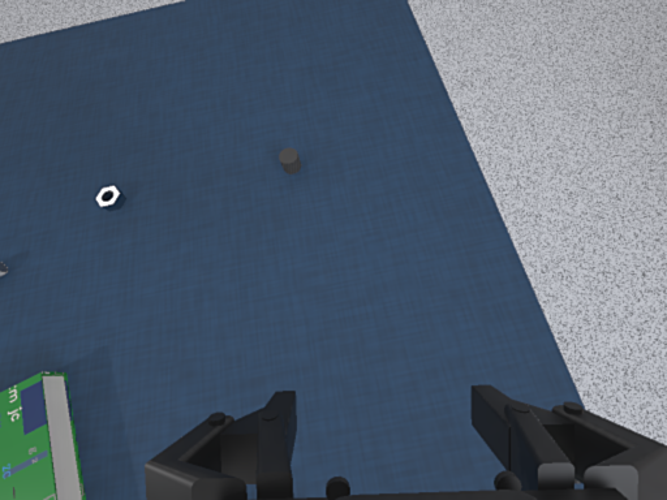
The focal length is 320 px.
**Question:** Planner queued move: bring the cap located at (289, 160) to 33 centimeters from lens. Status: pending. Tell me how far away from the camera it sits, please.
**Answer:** 28.3 centimeters

